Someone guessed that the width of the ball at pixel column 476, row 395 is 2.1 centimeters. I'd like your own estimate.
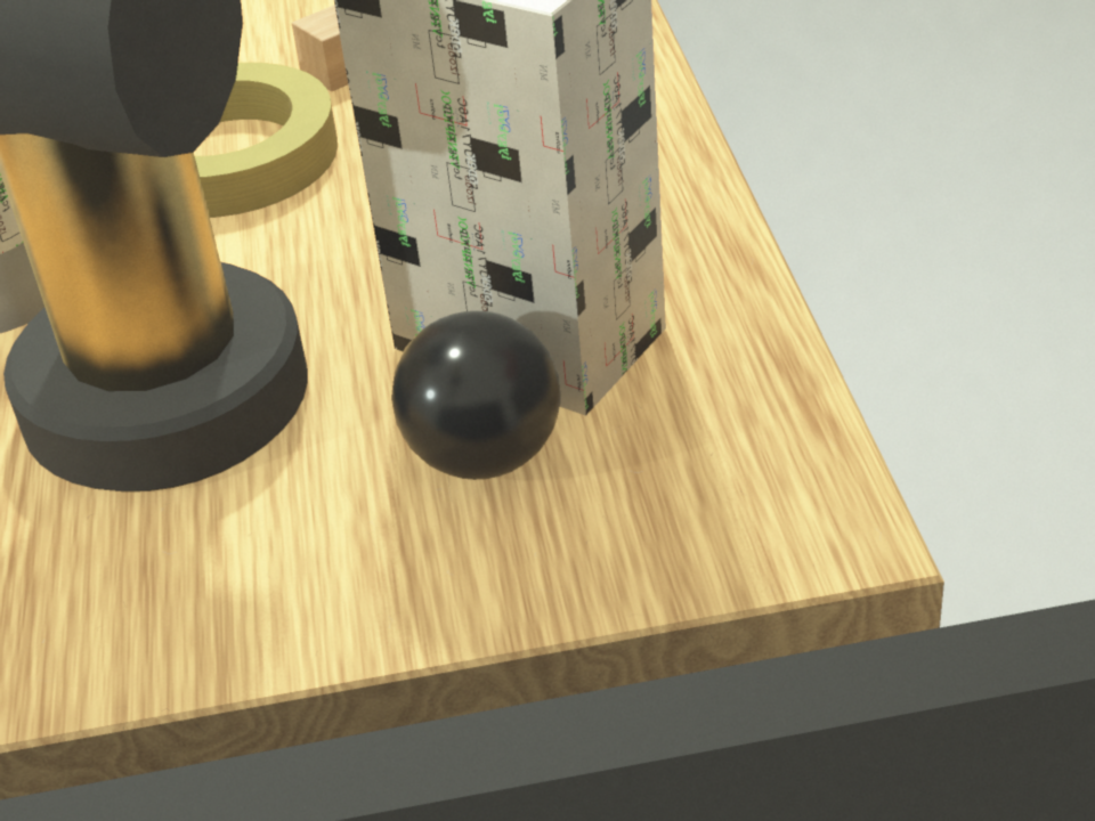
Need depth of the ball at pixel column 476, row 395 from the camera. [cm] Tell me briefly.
The range from the camera to the ball at pixel column 476, row 395 is 64.1 centimeters.
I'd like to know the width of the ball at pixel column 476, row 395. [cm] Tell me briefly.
The width across the ball at pixel column 476, row 395 works out to 6.5 centimeters.
